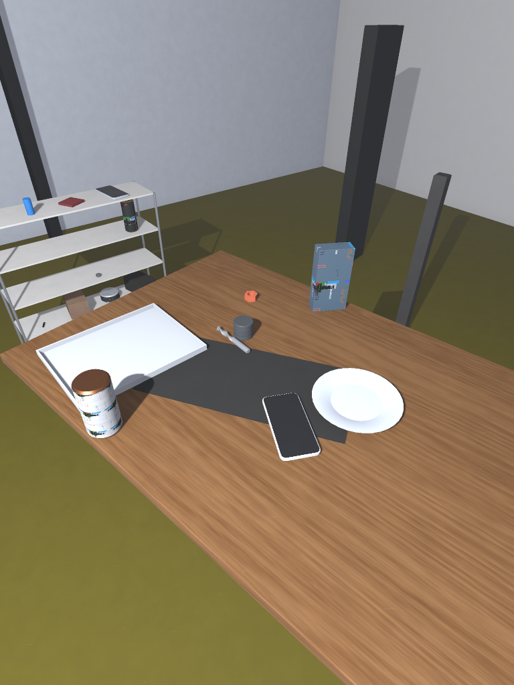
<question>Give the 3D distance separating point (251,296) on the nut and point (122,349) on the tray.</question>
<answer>37.3 centimeters</answer>
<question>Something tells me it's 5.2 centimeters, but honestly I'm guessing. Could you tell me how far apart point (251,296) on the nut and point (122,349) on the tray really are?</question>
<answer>37.3 centimeters</answer>
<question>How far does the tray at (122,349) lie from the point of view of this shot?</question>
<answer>99.2 centimeters</answer>
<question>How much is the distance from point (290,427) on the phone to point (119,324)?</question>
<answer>53.5 centimeters</answer>
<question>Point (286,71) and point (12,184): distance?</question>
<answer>262.6 centimeters</answer>
